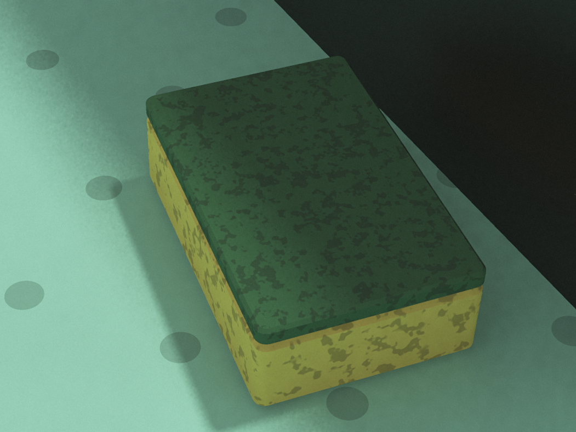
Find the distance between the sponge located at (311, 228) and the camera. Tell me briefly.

It's roughly 37.3 centimetres from the lens.

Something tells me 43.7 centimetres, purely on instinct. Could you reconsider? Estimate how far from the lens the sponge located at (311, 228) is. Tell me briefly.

It's about 37.3 centimetres away.

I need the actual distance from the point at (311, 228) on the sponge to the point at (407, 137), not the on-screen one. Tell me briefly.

It comes to 9 centimetres.

